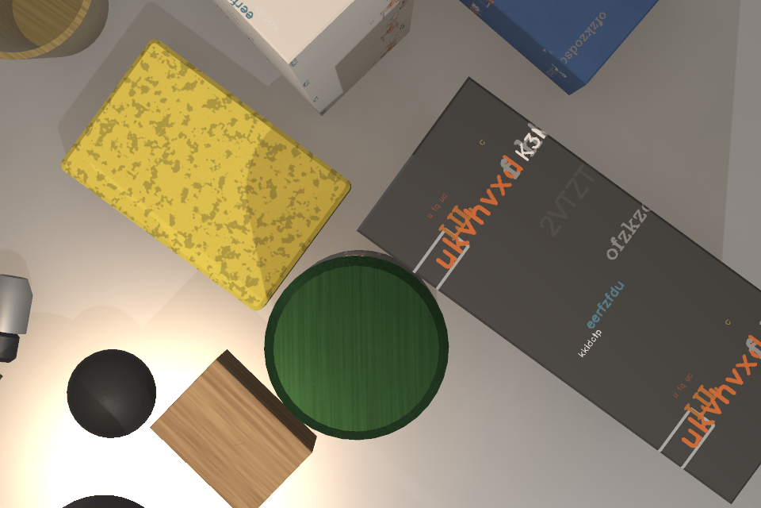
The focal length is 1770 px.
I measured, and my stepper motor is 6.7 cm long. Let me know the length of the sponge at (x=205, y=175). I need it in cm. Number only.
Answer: 11.1
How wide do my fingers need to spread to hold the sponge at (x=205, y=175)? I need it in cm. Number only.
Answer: 7.2
